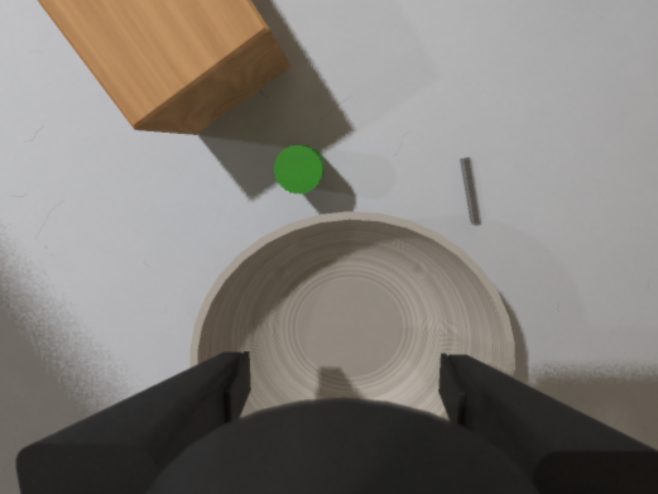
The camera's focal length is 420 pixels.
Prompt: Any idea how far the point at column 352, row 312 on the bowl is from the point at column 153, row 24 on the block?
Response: 142 millimeters

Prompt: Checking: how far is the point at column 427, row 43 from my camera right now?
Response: 180 millimeters

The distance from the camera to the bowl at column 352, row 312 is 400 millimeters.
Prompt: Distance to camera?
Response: 400 millimeters

